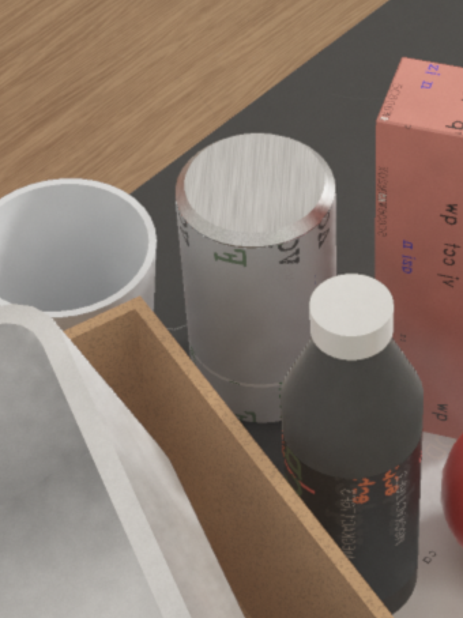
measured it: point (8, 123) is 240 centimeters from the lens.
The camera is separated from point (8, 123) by 240 centimeters.
